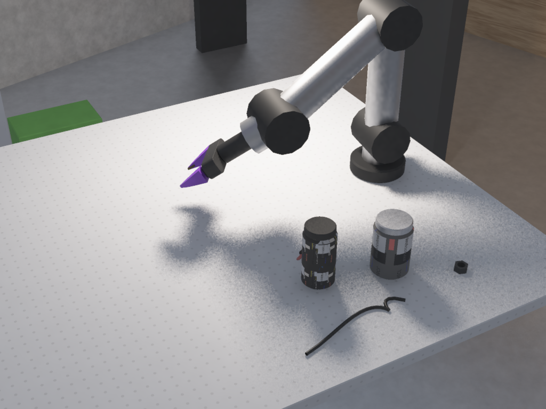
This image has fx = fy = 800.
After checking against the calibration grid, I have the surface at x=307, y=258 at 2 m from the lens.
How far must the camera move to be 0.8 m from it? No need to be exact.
1.2 m.

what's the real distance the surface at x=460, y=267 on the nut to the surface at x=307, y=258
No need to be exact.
0.4 m.

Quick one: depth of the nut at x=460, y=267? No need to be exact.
2.1 m.

